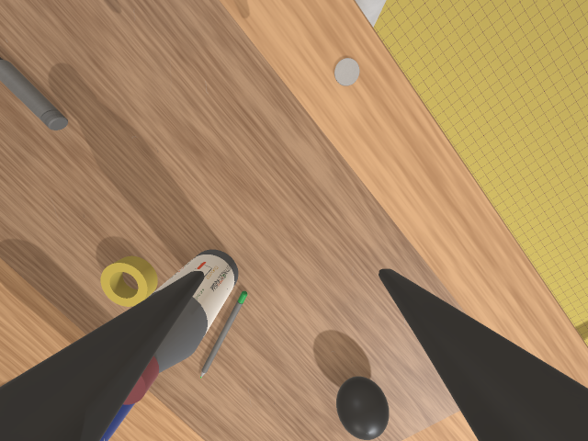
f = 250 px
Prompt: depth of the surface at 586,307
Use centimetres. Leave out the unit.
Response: 105.2

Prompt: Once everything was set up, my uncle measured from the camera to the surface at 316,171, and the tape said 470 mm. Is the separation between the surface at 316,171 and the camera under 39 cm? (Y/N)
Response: N

